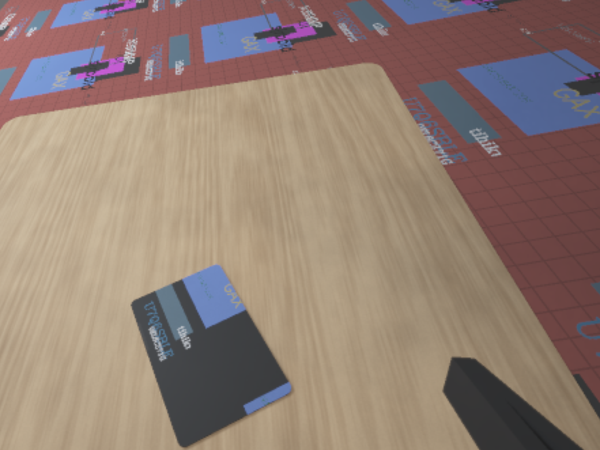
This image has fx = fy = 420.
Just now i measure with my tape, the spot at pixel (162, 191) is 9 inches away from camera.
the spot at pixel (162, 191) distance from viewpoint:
9 inches
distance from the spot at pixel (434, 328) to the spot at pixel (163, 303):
4 inches
